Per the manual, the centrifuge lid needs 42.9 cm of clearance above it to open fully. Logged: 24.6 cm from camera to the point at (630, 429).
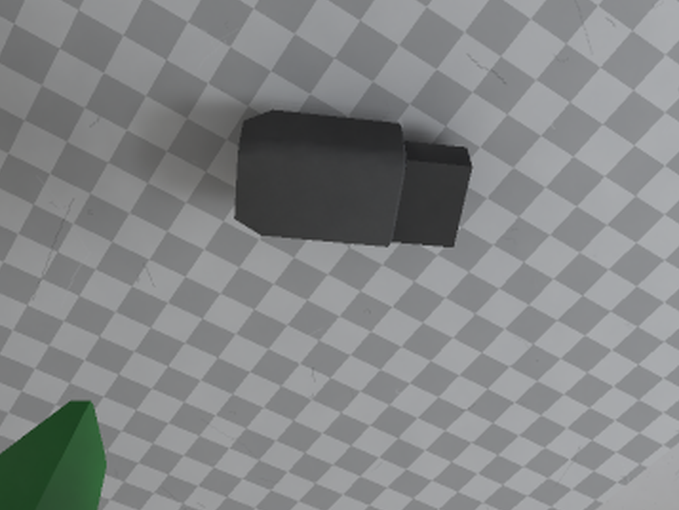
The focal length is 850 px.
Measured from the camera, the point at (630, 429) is 24.6 cm away.
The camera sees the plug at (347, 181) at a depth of 17.5 cm.
